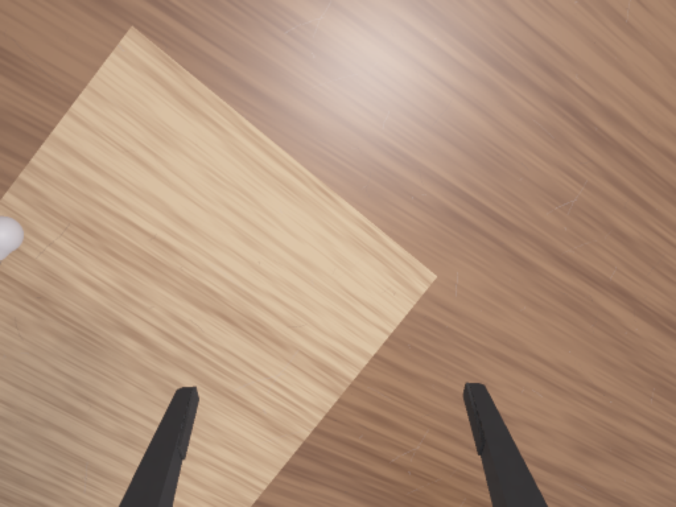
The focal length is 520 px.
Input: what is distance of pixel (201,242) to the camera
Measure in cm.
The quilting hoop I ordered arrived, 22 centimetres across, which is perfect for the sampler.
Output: About 33.1 centimetres from the camera.
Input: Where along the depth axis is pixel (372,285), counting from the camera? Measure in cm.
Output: 36.6 centimetres or so.
